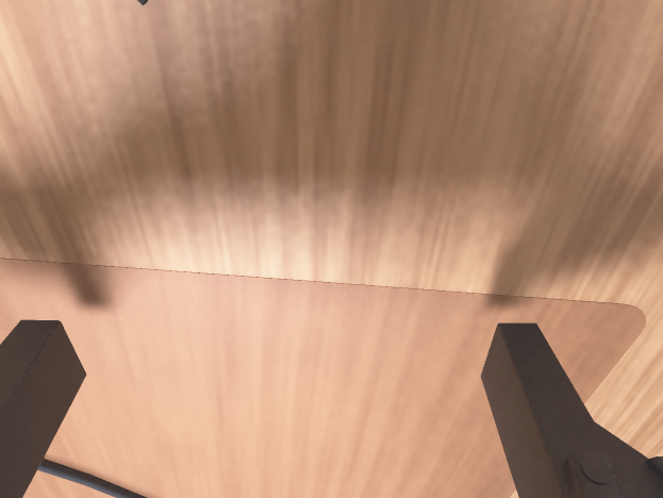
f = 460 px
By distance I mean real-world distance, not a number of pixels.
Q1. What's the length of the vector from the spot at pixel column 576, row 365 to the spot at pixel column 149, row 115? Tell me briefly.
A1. 14 centimetres or so.

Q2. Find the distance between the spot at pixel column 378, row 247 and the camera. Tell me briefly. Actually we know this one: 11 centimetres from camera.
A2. The depth is 11 centimetres.

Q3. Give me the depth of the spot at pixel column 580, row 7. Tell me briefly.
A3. That's 8 centimetres.

